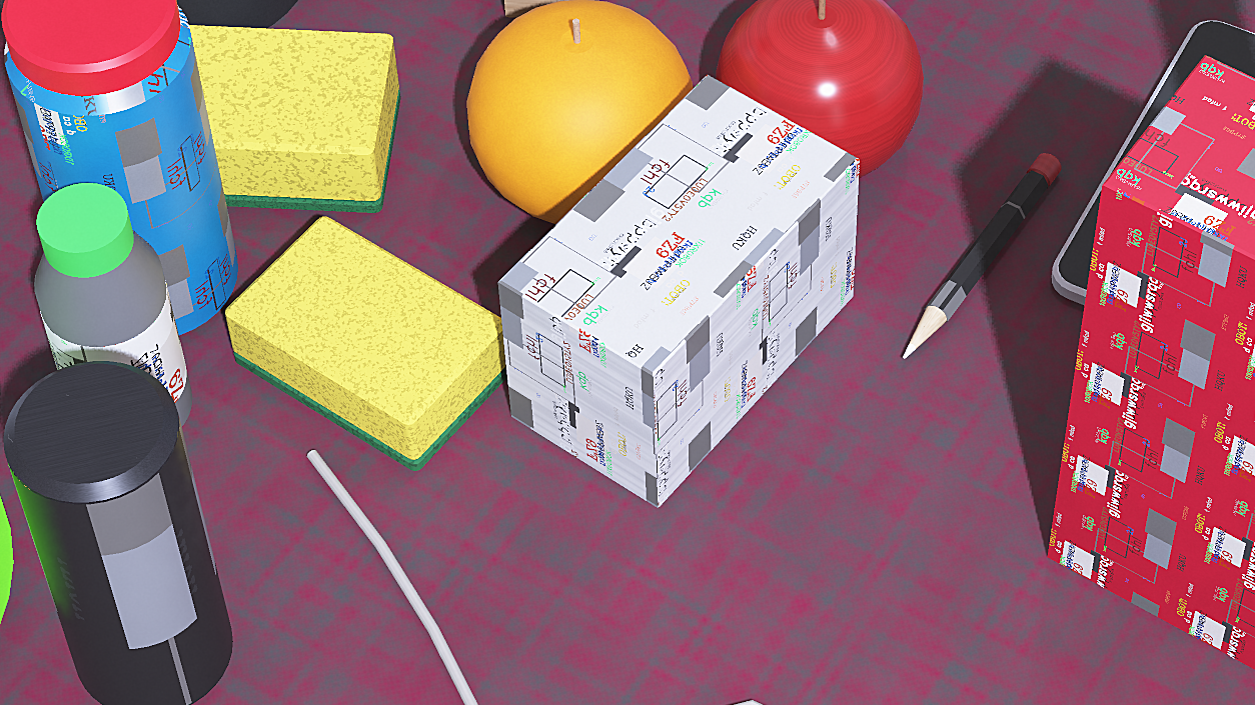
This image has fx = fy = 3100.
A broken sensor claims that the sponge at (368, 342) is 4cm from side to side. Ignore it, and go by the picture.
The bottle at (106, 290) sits 103cm from the camera.
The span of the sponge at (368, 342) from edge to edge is 6cm.
